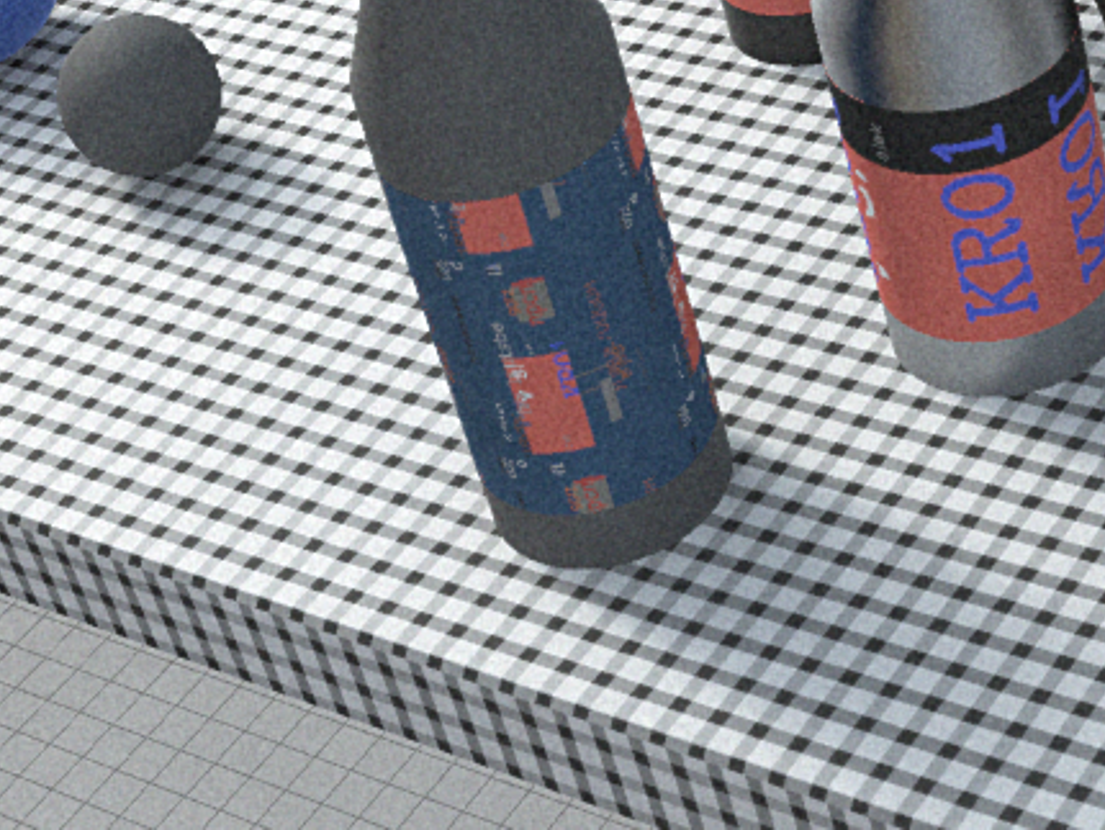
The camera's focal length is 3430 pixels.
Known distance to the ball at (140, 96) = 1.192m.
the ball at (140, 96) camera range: 1.192m
